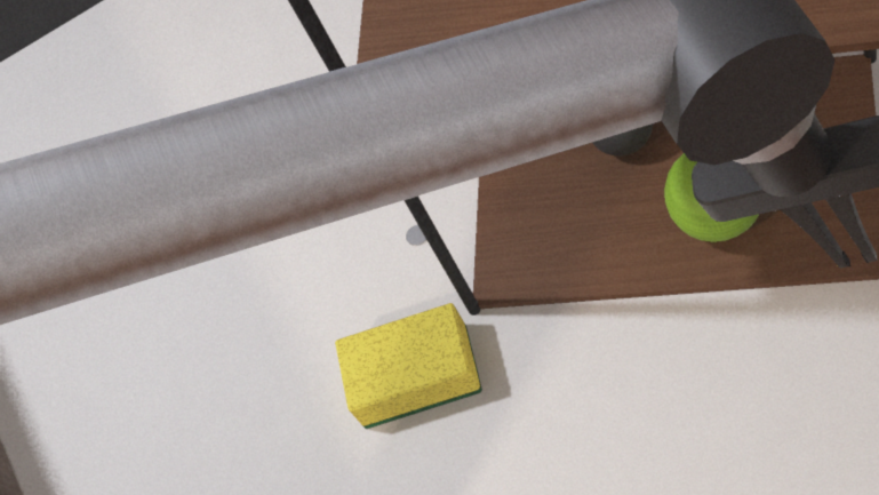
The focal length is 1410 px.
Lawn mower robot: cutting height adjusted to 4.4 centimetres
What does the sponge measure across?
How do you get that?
Depth ≈ 103.4 cm
Edges: (392, 321), (421, 410)
Apparent span = sqrt((421 - 392)^2 + (410 - 321)^2) = 94 px
Real span = depth * apparent span / focal length = 103.4 * 94 / 1410 = 6.9 cm
